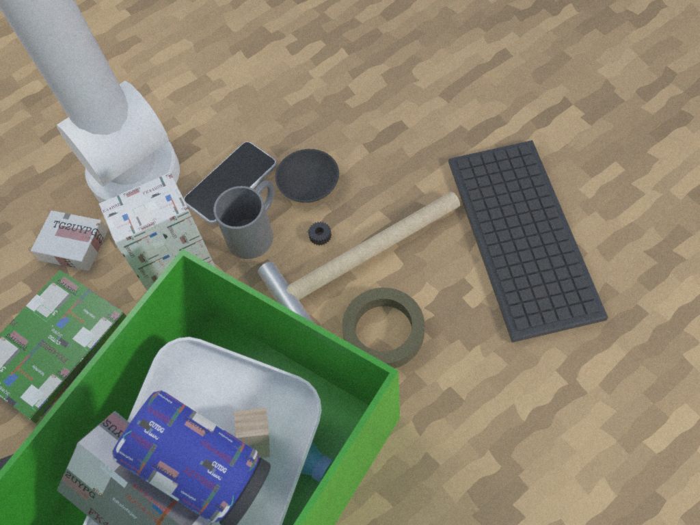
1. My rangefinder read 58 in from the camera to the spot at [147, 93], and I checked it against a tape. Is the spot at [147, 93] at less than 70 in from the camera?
Yep.
